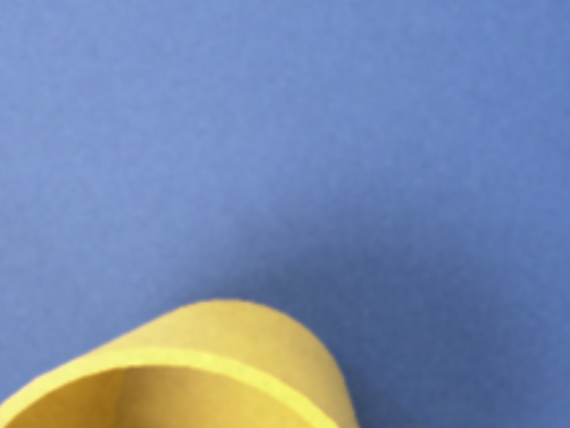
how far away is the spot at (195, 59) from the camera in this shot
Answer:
Close to 311 millimeters.
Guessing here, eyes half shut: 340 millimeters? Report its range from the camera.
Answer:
311 millimeters.
